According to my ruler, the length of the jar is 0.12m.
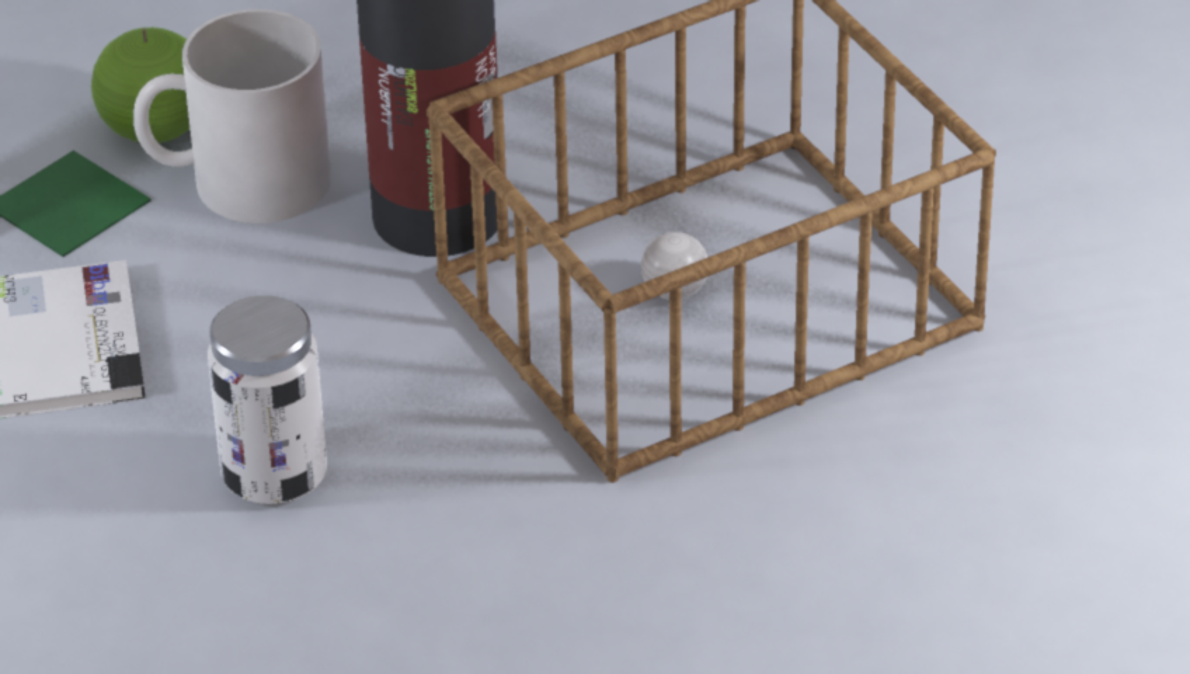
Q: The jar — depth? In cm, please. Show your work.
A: True span = 12.0 cm (your figure)
Opposite edges: (256, 297), (279, 503)
Apparent span = √((279 − 256)² + (503 − 297)²) = 207 px
Focal length ≈ 3810 px
Depth = focal length × true span / apparent span = 3810 × 12.0 / 207 = 220.9 cm
